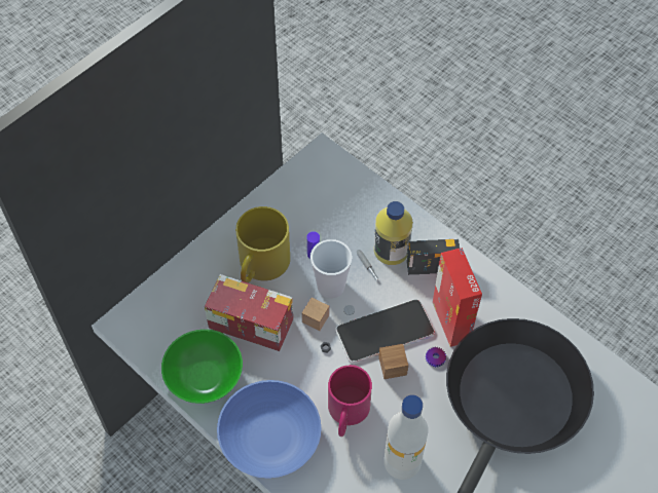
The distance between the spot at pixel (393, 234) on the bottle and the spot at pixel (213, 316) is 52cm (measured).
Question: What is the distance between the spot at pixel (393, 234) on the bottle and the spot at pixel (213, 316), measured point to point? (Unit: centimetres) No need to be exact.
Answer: 52cm

